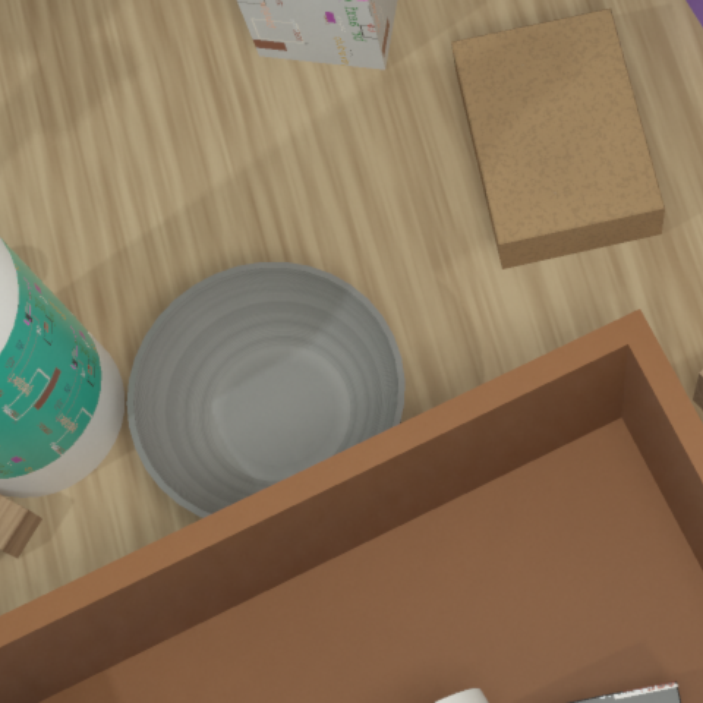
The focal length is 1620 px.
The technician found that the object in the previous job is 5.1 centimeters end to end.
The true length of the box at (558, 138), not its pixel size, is 11 centimeters.
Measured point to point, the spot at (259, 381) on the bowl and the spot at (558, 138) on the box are 19 centimeters apart.
